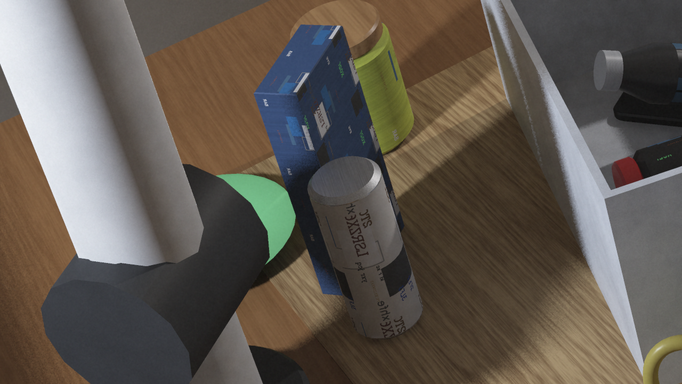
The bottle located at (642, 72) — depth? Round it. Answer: ~1.7 meters
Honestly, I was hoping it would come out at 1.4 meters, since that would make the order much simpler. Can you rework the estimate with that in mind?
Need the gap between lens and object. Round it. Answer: ~1.7 meters
